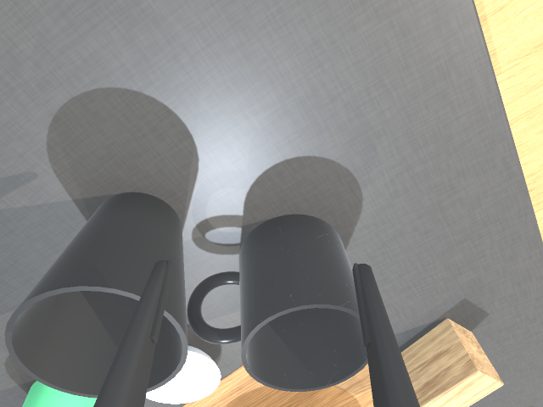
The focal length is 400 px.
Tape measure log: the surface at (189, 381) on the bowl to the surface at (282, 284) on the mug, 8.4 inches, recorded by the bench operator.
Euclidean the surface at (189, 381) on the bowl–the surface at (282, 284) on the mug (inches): 8.4
